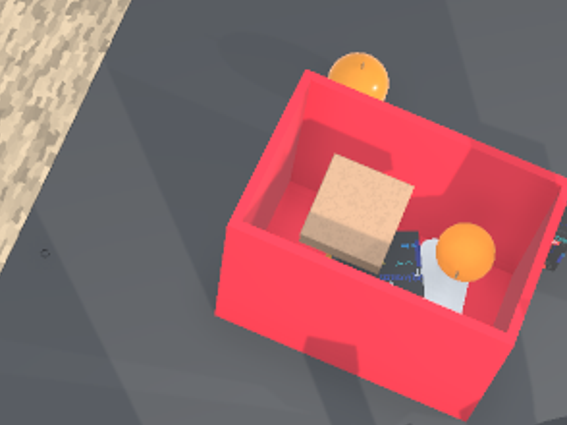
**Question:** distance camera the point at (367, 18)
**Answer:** 1.82 m

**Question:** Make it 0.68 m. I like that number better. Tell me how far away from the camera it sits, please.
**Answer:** 1.82 m

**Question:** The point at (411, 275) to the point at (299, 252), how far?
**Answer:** 0.17 m

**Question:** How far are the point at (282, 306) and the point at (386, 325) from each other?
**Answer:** 0.12 m

